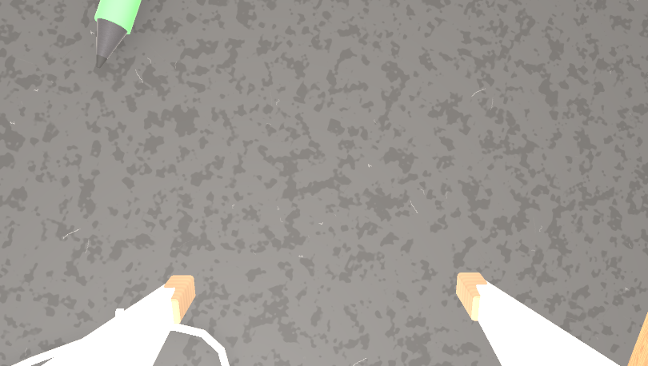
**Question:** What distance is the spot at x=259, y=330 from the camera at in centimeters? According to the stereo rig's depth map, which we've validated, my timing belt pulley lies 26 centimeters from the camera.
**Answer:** Somewhere near 20.7 centimeters.

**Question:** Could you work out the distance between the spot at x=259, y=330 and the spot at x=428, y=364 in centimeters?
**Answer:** Just about 9 centimeters.

